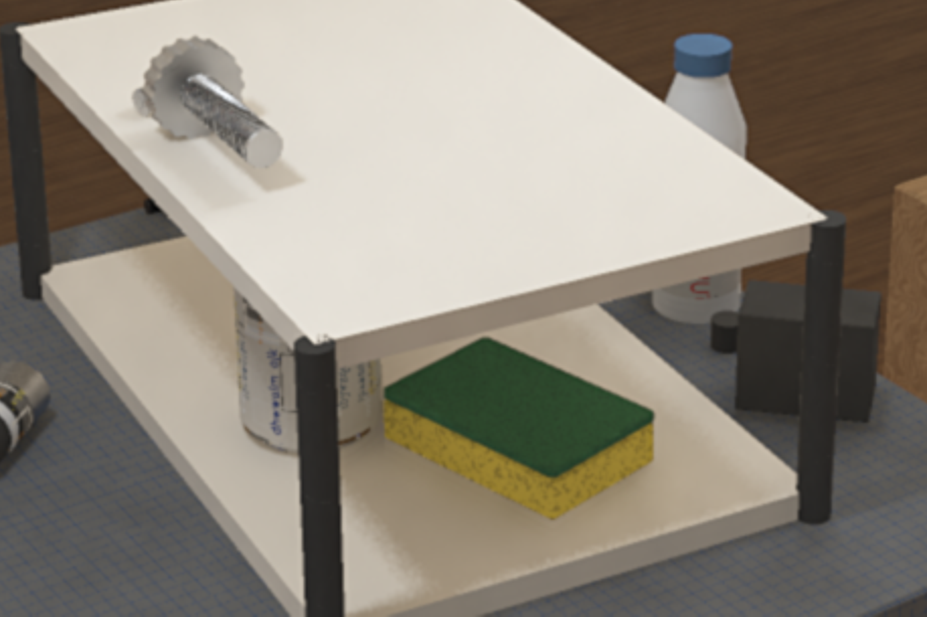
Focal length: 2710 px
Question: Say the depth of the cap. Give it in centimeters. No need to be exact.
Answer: 144

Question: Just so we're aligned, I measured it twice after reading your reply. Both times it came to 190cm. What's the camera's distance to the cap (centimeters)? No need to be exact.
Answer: 190

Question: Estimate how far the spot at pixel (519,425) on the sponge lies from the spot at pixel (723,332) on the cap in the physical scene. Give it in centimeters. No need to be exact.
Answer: 25

